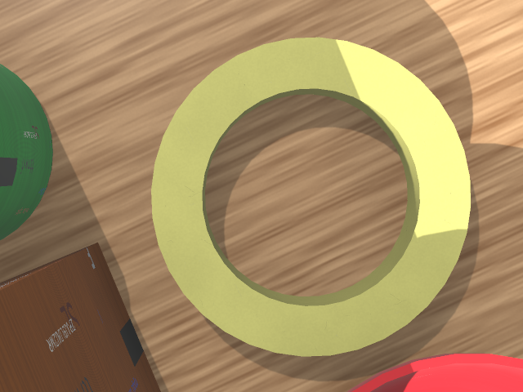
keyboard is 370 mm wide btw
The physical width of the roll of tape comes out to 111 mm.
